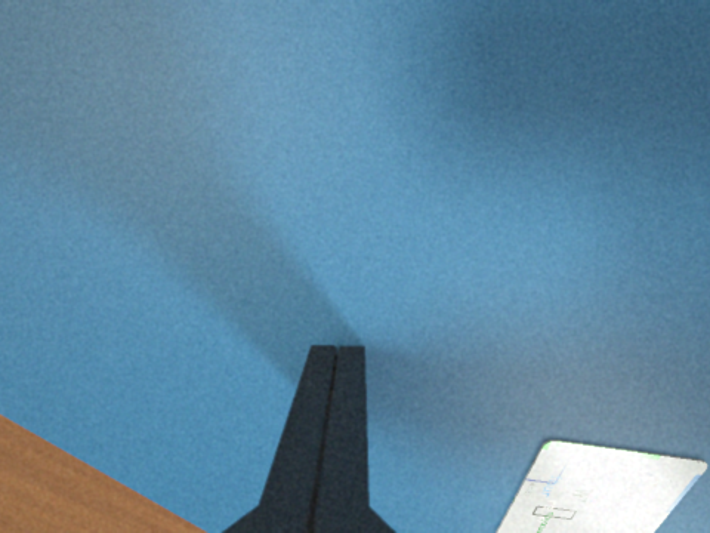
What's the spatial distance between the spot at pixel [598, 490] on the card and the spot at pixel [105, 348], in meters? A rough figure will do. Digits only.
0.16
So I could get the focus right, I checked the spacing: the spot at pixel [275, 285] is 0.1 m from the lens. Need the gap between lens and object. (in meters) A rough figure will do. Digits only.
0.1
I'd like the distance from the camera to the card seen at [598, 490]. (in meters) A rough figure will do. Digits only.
0.13
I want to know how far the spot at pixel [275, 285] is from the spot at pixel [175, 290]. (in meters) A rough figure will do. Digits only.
0.03
